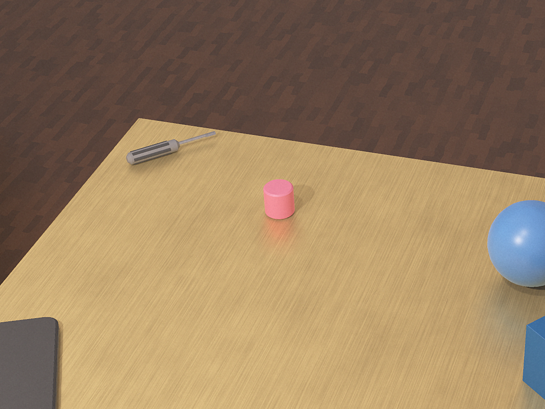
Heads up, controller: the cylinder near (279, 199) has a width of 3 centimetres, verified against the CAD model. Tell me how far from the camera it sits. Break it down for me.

Physical span ≈ 3.0 cm (as stated)
Edge pixels: (264, 200), (293, 198)
Span in pixels = √((293 - 264)² + (200 - 198)²) = 29 px
Focal length ≈ 1270 px
Depth = focal length · physical span / span in pixels = 1270 · 3.0 / 29 = 131.4 cm
